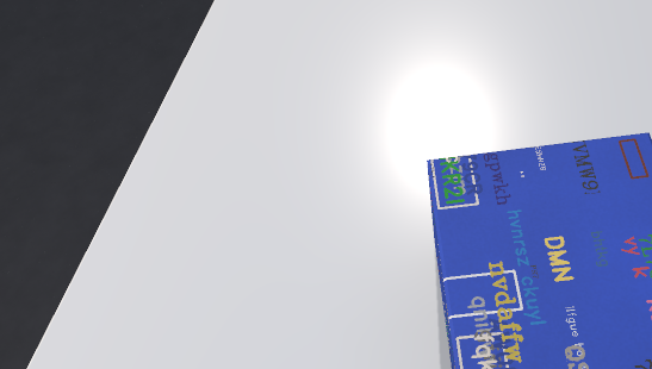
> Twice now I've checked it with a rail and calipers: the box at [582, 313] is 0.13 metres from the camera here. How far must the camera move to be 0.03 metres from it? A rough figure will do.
0.1 metres
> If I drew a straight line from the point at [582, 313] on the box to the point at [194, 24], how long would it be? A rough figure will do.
1.26 metres
